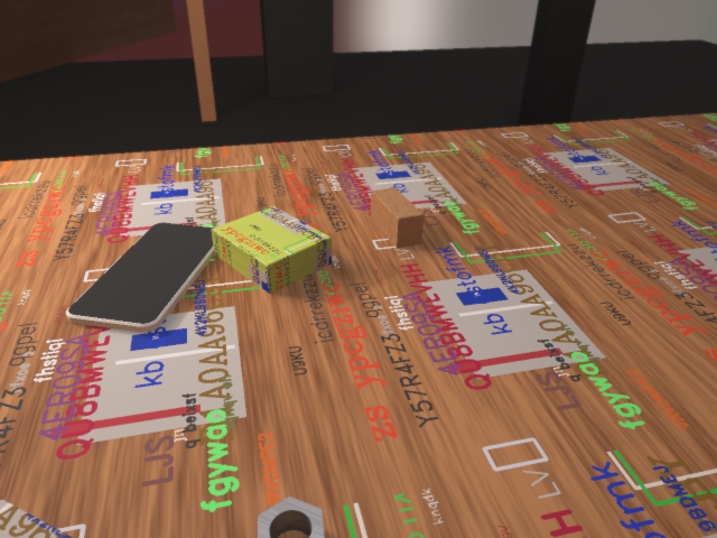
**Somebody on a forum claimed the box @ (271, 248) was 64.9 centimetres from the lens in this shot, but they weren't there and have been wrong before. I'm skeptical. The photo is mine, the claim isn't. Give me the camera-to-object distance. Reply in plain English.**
That's 49 centimetres.

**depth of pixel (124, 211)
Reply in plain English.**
It's 60.6 centimetres away.

